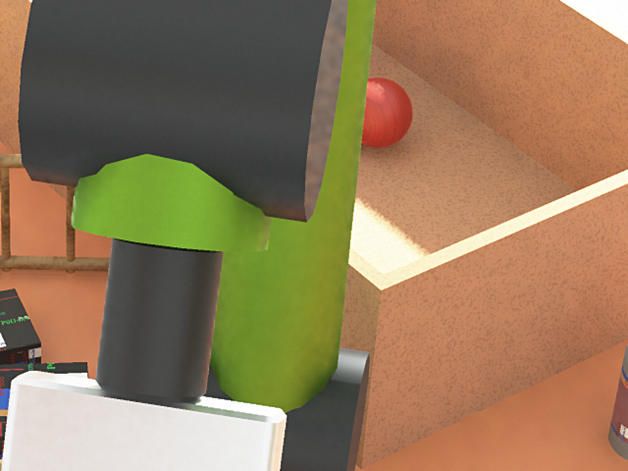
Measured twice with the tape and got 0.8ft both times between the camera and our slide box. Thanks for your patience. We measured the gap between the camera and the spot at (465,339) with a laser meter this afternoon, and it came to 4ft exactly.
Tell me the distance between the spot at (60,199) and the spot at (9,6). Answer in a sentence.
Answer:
The spot at (60,199) and the spot at (9,6) are 0.4ft apart.
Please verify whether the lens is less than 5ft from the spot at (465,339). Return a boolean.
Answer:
True
